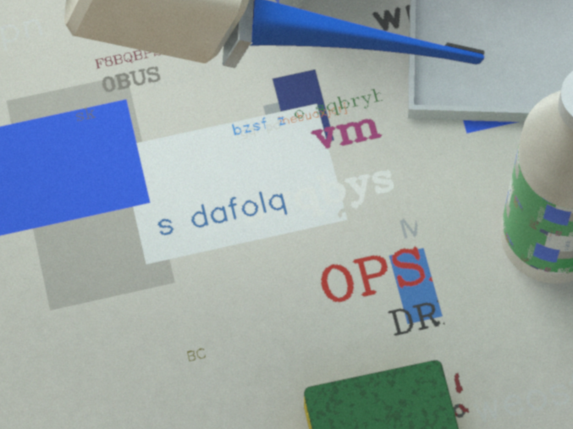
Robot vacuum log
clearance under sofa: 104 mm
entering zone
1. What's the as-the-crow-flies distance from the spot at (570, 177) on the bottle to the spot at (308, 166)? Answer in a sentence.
I'd say 189 mm.
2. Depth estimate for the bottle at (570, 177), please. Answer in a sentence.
The camera is 1035 mm from the bottle at (570, 177).
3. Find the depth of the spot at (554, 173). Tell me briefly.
About 1037 mm from the camera.
